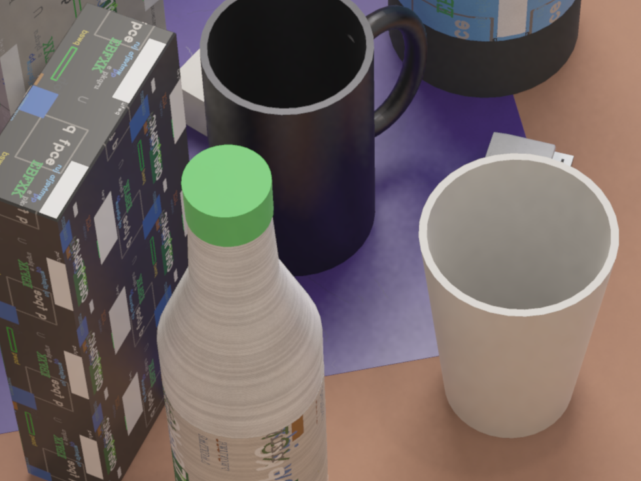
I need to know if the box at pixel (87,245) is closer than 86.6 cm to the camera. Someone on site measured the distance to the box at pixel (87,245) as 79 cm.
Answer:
Yes
